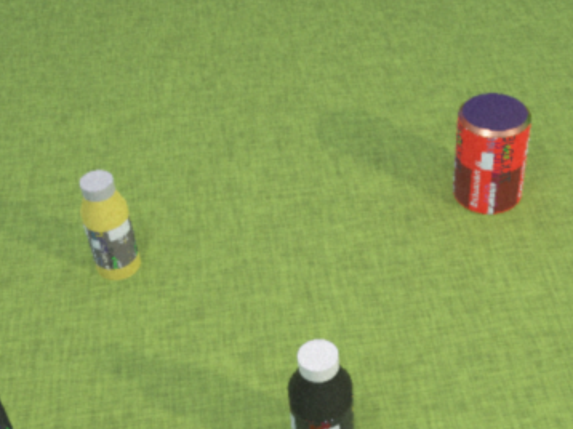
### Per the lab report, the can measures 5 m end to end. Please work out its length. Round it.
5 m can't be right. It looks like about 5 inches.

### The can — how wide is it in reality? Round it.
3 inches.

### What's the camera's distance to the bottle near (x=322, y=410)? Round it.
28 inches.

